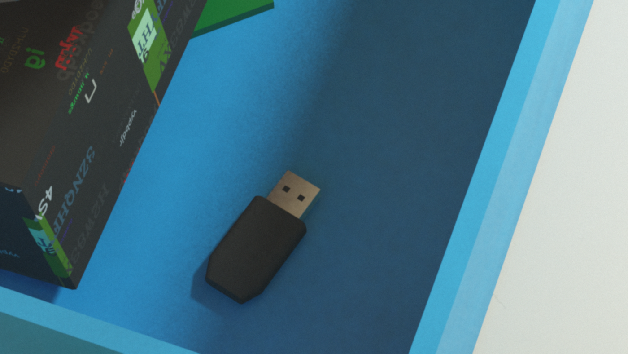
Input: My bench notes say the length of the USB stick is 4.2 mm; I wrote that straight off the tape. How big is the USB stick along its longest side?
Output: That 4.2 mm doesn't fit this picture. I'd estimate 4.2 centimetres.
